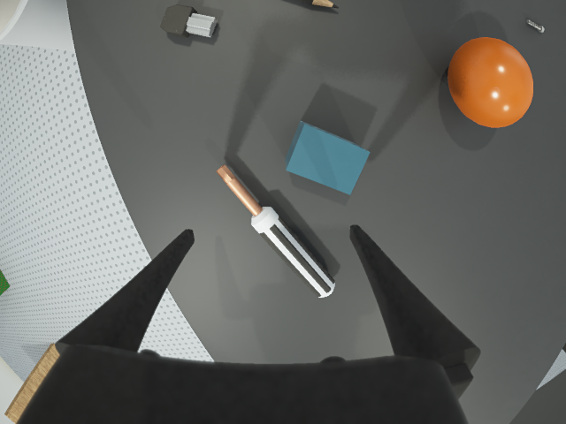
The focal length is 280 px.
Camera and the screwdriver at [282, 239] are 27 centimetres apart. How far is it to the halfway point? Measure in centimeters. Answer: 13.5 centimetres
